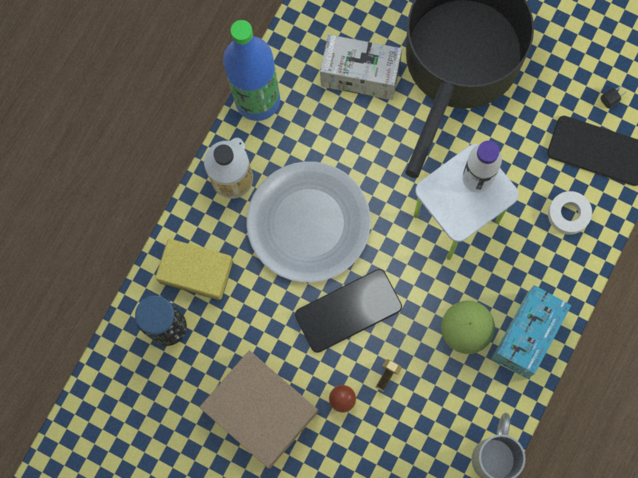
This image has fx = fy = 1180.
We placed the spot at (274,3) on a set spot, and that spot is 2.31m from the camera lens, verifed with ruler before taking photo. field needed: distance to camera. 2.31m
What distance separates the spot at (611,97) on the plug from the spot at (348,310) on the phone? 0.47m
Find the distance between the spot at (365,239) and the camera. 1.62m
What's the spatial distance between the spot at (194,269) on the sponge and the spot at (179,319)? 0.09m
